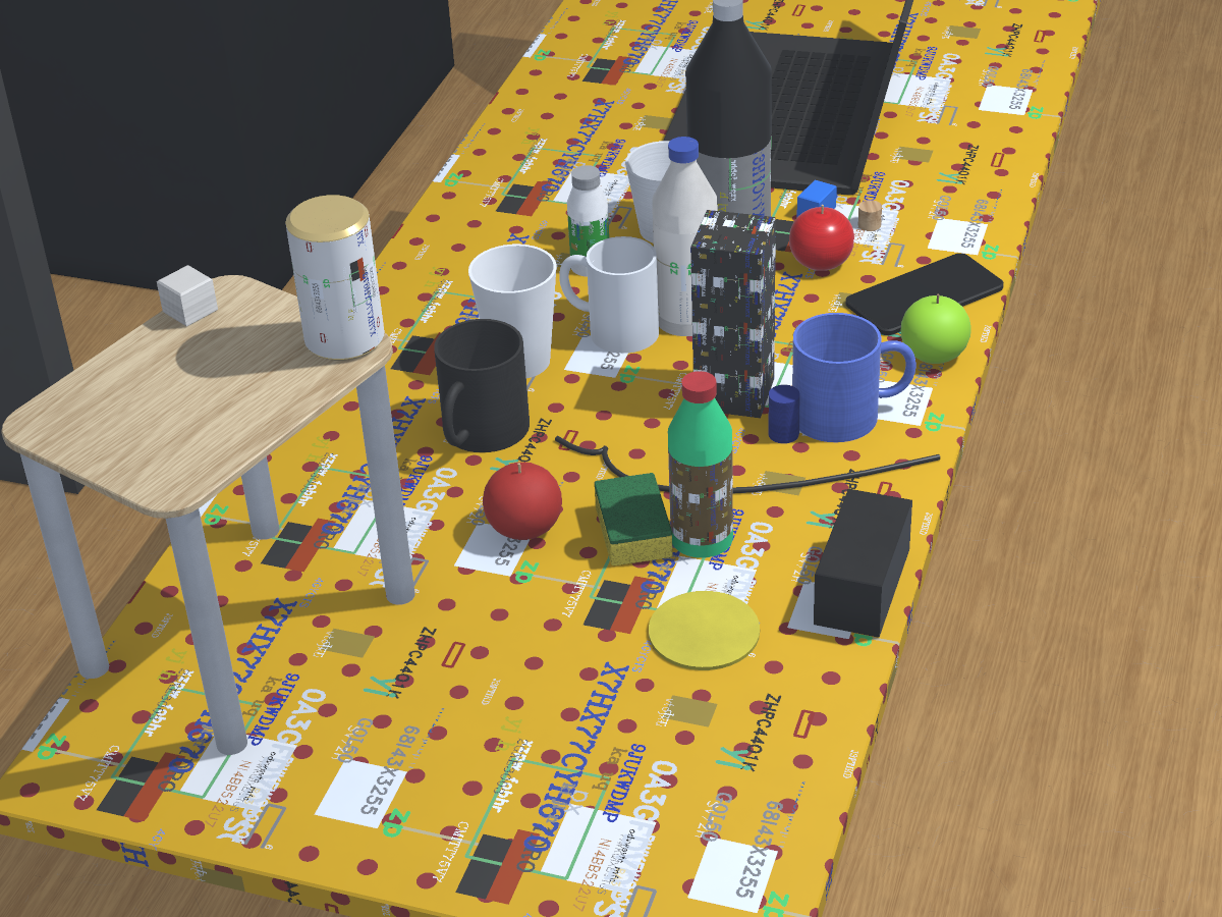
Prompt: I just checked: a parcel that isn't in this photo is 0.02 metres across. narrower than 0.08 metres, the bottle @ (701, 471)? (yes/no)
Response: Yes.

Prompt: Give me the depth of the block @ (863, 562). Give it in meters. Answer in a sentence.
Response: It's about 1.84 metres away.

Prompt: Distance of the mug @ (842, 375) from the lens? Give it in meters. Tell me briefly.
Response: Looks like 2.02 metres.

